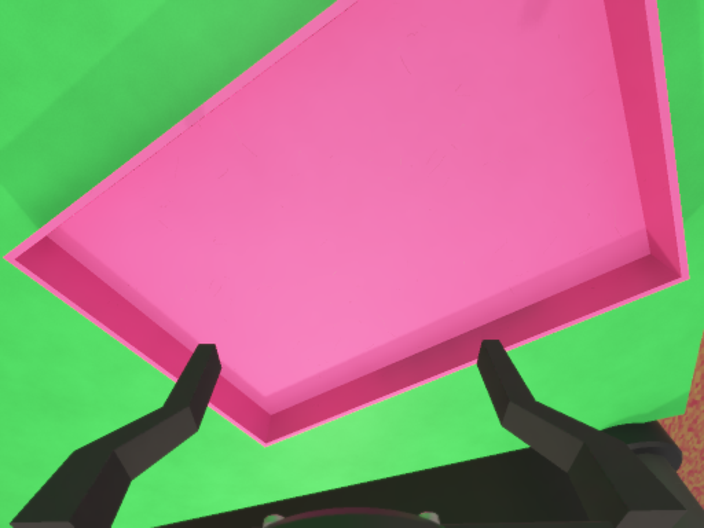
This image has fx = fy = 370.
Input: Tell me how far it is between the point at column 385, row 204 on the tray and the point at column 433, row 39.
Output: About 3 inches, straight-line.
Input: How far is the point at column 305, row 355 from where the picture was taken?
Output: Looks like 10.2 inches.
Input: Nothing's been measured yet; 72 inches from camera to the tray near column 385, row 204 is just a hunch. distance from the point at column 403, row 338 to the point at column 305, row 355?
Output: Somewhere around 2.7 inches.
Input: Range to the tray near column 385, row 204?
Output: Maybe 7.7 inches.
